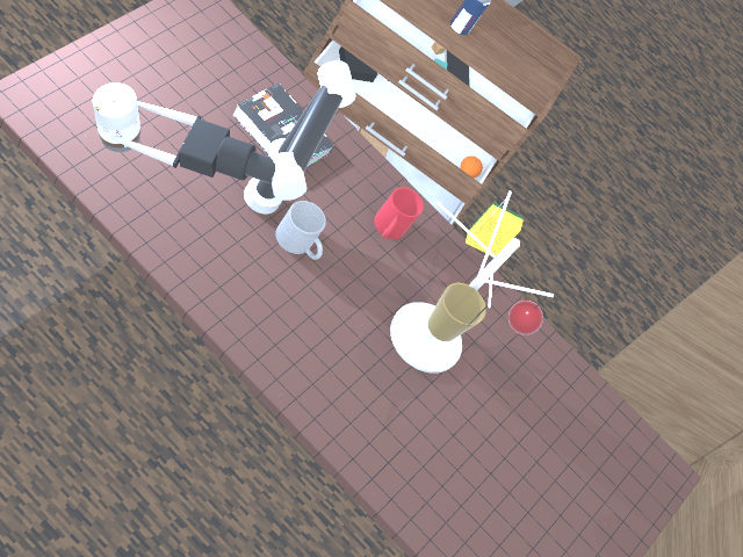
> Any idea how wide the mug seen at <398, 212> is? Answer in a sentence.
The span of the mug seen at <398, 212> from edge to edge is 7 cm.
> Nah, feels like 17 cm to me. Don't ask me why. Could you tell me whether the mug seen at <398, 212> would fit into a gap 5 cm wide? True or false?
False.
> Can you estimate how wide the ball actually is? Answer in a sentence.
For the ball, the width is 6 cm.
